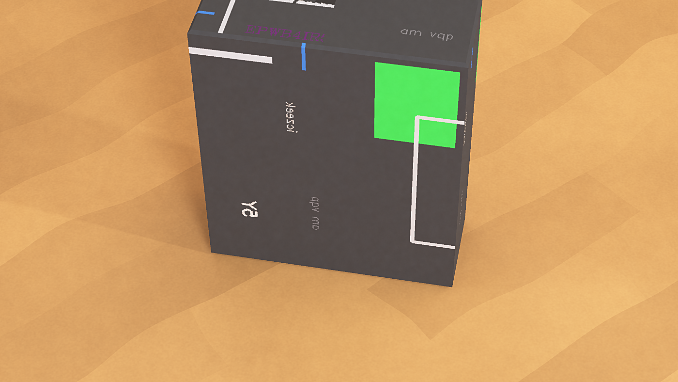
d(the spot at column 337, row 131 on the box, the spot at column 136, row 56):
0.125 metres
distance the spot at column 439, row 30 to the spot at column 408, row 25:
0.008 metres
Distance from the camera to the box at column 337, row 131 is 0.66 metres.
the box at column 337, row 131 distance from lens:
0.66 metres
